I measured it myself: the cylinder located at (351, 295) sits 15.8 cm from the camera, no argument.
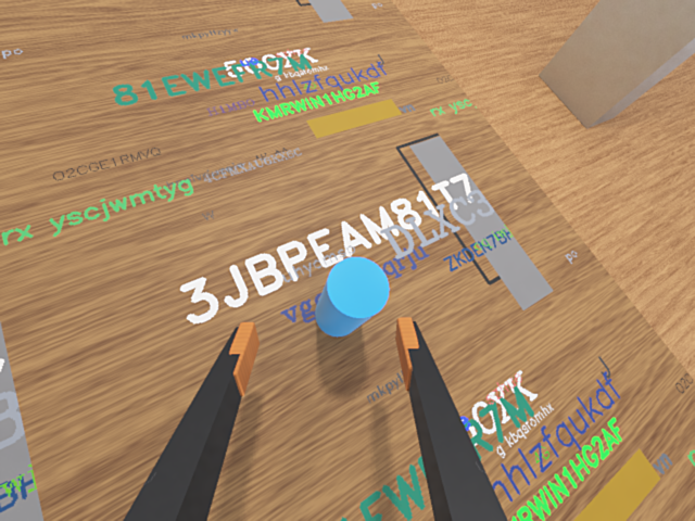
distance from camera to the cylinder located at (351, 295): 15.8 cm.
